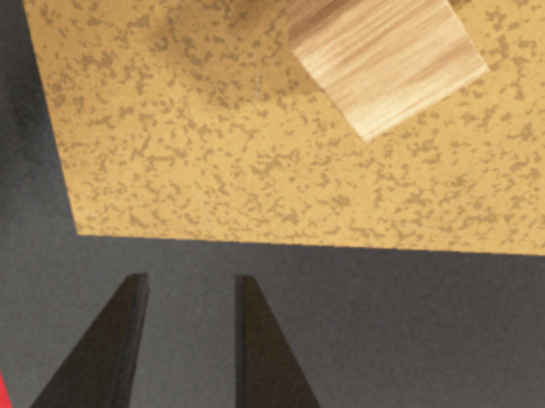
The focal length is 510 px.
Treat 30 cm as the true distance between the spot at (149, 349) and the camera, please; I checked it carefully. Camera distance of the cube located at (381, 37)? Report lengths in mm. 123 millimetres.
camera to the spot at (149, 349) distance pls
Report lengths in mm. 300 millimetres.
